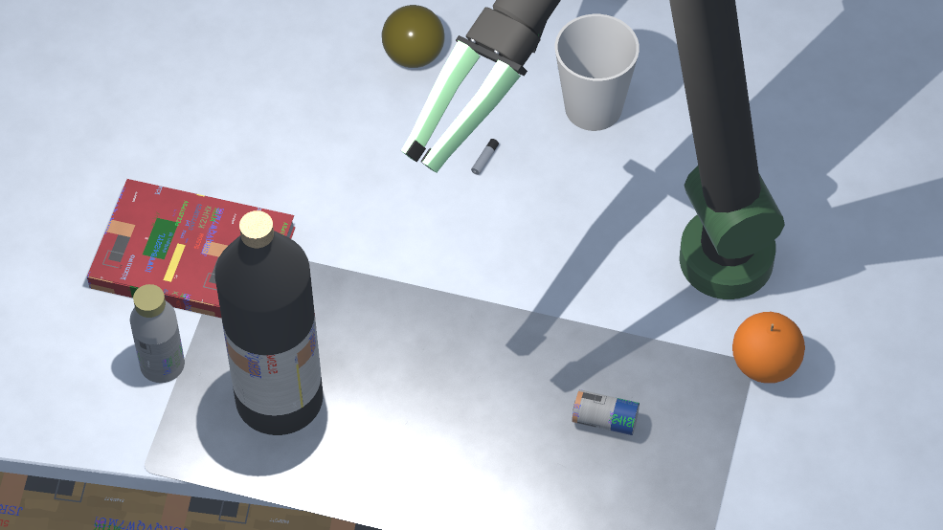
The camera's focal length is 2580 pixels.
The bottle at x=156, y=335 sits 8.3 feet from the camera.
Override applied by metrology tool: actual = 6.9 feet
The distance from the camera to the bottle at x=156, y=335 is 6.9 feet.
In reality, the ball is 0.2 feet wide.
